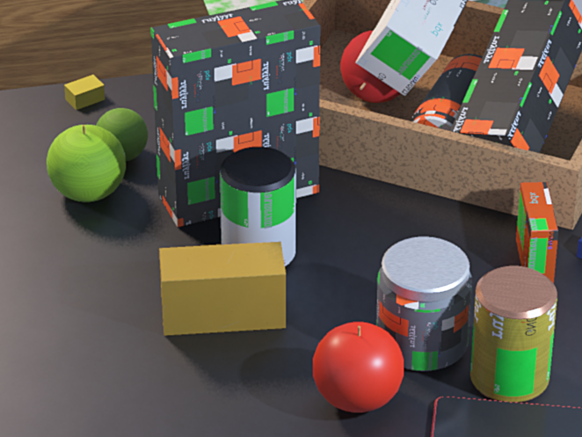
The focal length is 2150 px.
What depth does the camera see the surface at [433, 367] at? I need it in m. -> 2.02m
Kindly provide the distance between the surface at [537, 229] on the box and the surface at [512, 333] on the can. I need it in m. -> 0.18m
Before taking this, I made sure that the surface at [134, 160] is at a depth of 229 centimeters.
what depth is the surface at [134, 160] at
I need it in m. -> 2.29m
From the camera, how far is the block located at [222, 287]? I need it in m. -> 2.04m
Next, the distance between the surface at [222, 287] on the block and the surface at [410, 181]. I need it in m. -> 0.3m
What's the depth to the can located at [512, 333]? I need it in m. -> 1.93m
